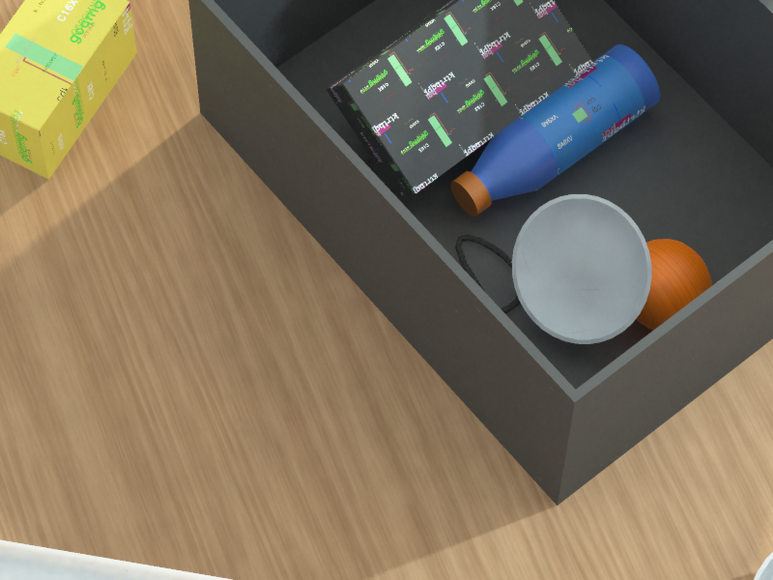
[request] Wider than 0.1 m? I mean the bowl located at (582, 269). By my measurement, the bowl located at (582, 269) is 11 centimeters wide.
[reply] yes
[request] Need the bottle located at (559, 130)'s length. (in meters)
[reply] 0.19 m
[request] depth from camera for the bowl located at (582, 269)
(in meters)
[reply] 2.07 m
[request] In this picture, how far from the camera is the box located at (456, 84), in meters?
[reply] 2.1 m
